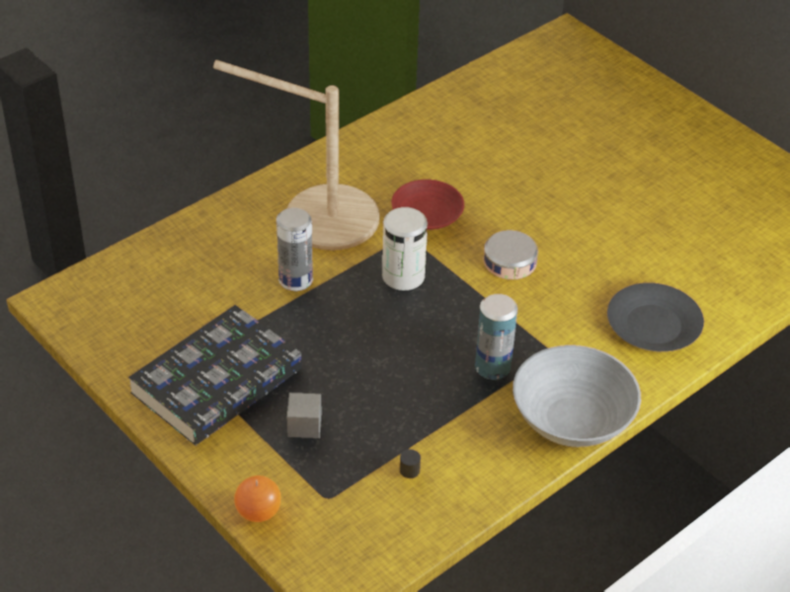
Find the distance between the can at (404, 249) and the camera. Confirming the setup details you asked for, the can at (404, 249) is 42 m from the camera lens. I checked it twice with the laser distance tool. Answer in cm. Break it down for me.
42 m can't be right, so I'll go by the picture.
Real size ≈ 6.4 cm
Edge pixels: (384, 248), (425, 249)
Size in the image = sqrt((425 - 384)^2 + (249 - 248)^2) = 41 px
Focal length ≈ 1540 px
Depth = focal length * real size / size in the image = 1540 * 6.4 / 41 = 240.4 cm
